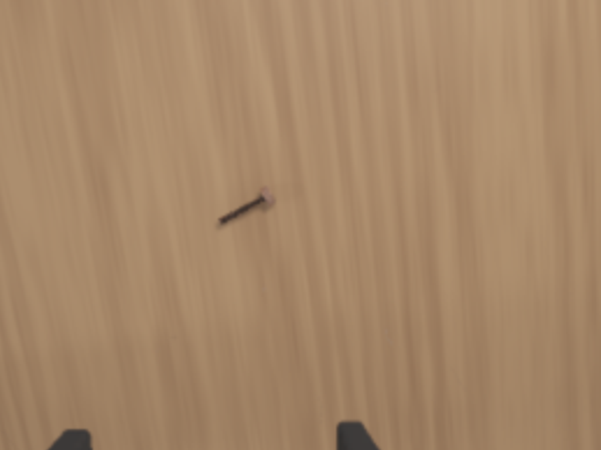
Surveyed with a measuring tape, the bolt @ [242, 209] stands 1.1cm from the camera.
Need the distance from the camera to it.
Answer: It looks closer to 28.4cm, so I'd double-check that 1.1cm.
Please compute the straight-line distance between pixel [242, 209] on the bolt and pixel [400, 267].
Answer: Around 8.9cm
